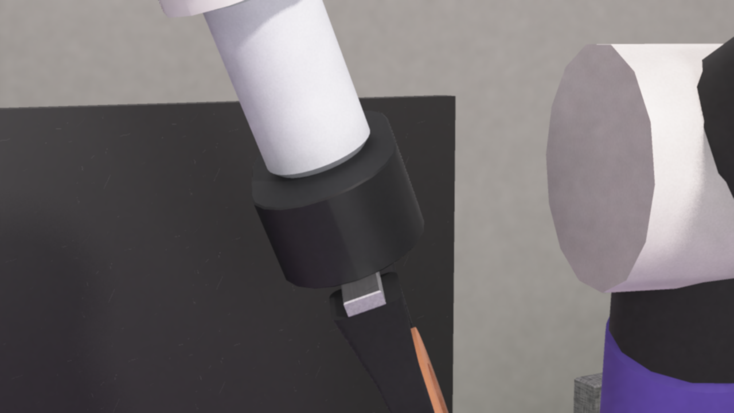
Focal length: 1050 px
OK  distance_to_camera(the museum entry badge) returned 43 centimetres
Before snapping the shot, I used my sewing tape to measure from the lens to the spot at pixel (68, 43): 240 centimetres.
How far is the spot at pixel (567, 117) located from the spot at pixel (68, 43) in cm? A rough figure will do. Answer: 224
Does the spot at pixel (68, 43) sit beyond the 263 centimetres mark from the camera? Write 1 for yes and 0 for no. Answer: 0
